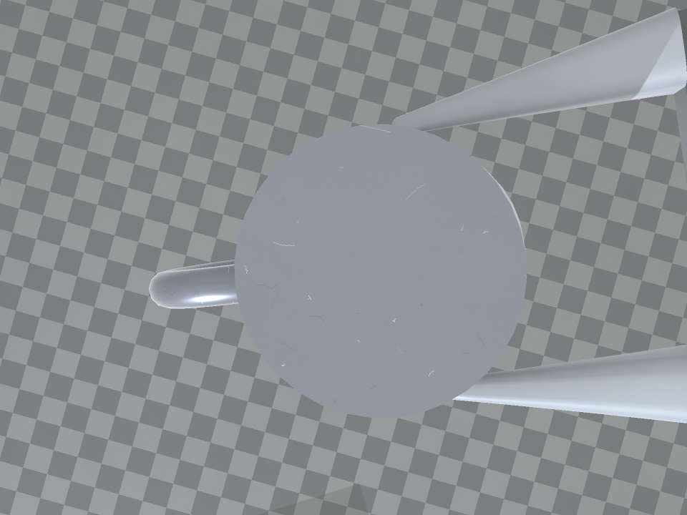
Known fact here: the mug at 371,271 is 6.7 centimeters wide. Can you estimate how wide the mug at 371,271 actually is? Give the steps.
Physical size = 6.7 cm (given)
So the width is 6.7 cm.
